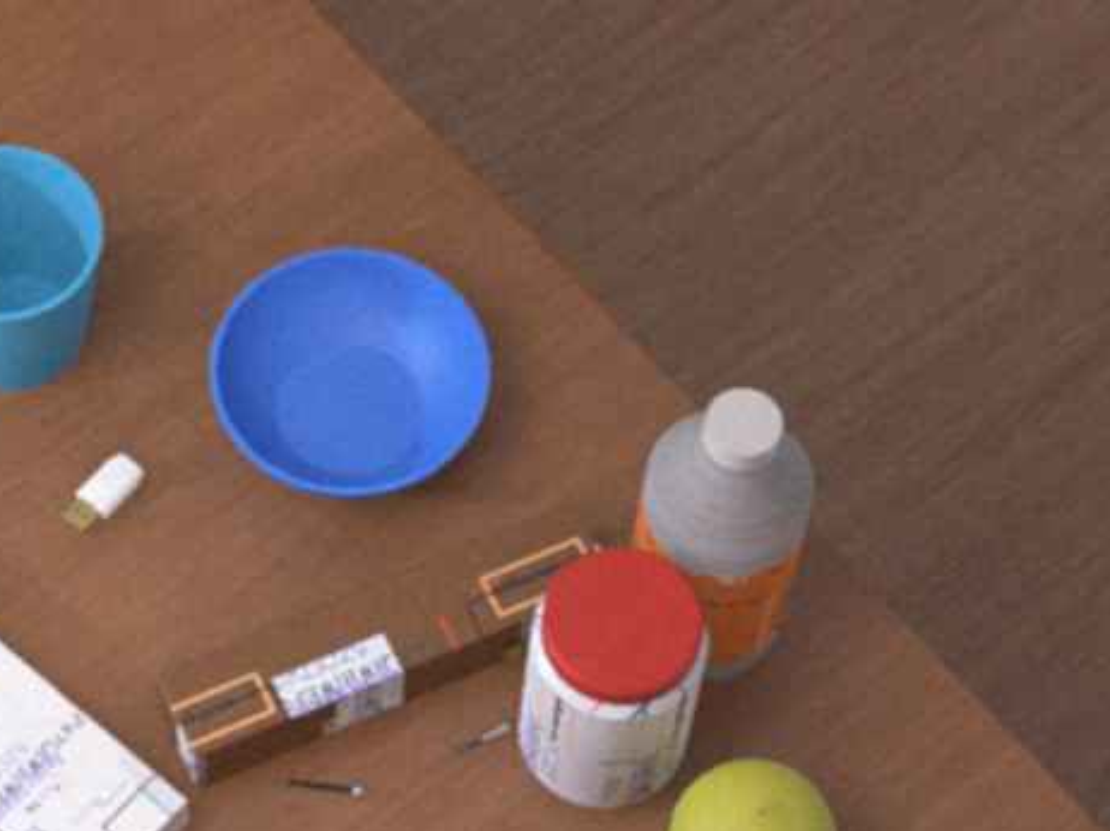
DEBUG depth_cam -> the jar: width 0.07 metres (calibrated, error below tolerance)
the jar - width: 0.07 metres
